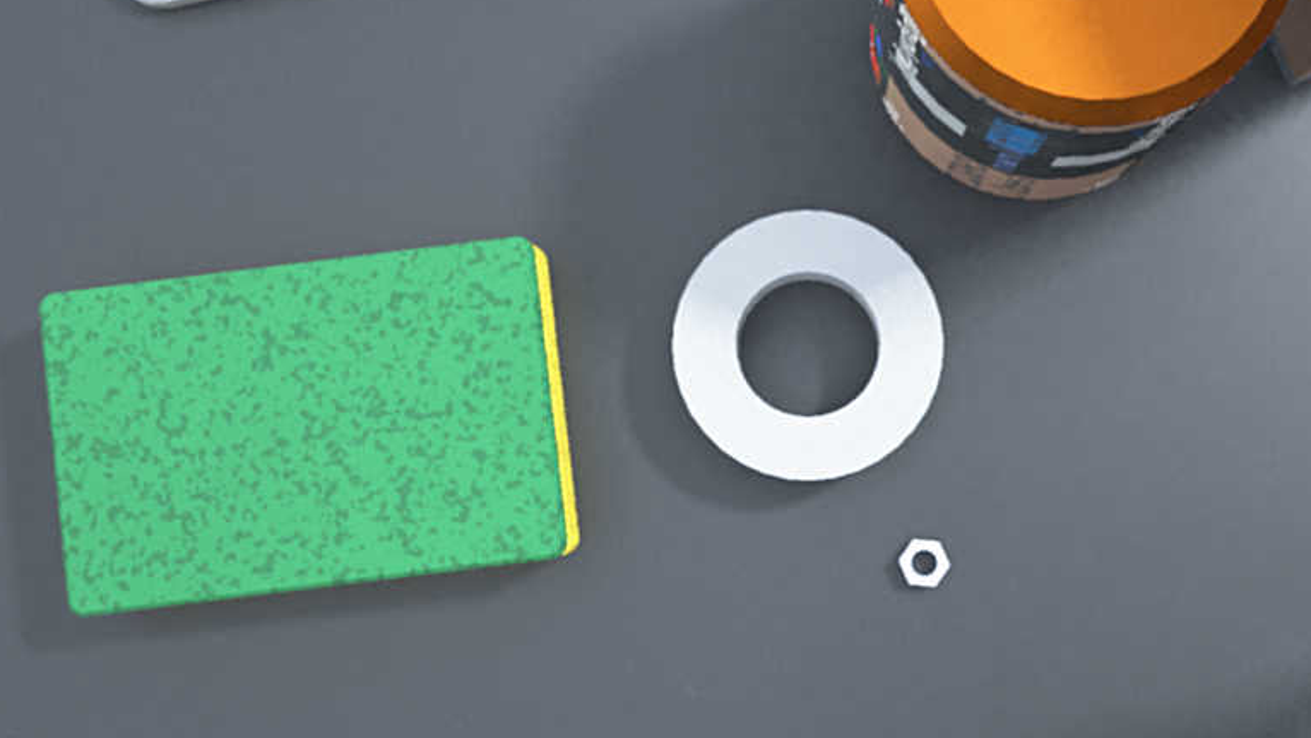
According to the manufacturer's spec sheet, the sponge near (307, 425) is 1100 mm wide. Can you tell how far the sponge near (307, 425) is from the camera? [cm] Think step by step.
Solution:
1100 mm can't be right, so I'll go by the picture.
Physical size ≈ 6.9 cm
Edges: (287, 266), (326, 586)
Apparent size = √((326 − 287)² + (586 − 266)²) = 322 px
Focal length ≈ 2000 px
Distance from the camera = focal length × physical size / apparent size = 2000 × 6.9 / 322 = 42.9 cm
